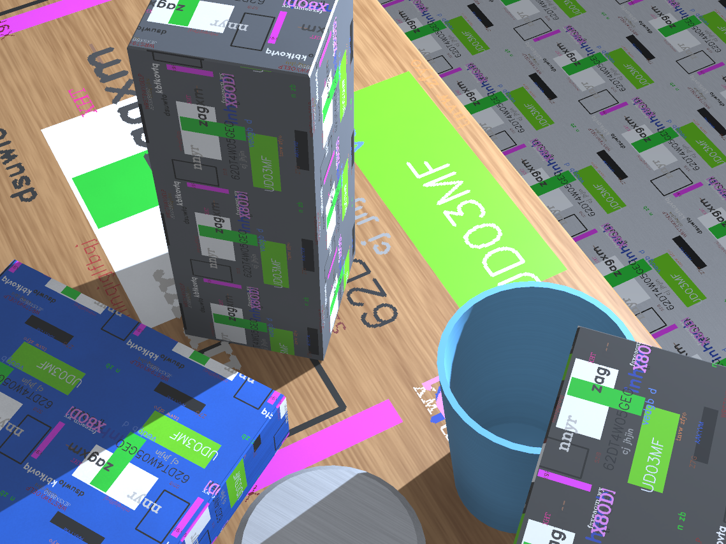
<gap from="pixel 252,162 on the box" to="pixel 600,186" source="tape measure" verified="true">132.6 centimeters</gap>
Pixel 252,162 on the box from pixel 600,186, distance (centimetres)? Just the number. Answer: 132.6
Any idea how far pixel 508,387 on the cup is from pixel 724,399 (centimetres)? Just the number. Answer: 21
